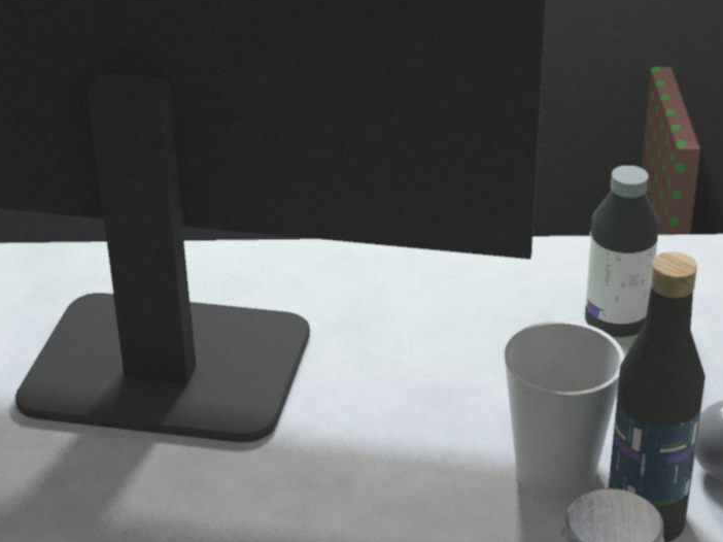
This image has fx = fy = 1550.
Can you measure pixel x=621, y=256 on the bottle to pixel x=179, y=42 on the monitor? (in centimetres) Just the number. 41.7
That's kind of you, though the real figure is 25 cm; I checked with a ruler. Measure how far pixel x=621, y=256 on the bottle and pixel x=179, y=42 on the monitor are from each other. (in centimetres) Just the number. 25
